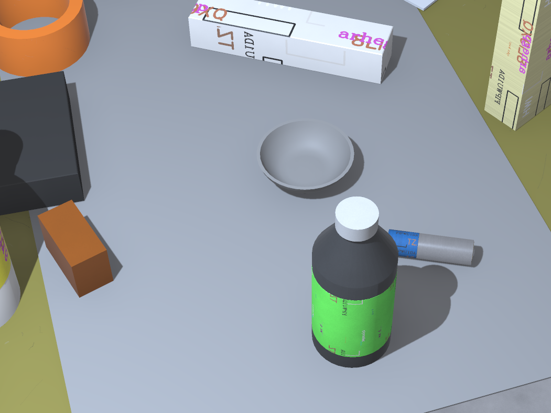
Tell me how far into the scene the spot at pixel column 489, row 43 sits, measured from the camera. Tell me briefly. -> Around 1118 mm.
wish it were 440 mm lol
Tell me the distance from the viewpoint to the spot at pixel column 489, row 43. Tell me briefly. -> About 1118 mm.
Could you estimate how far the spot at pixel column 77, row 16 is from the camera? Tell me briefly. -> 1086 mm.
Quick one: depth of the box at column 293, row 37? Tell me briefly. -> The depth is 1071 mm.
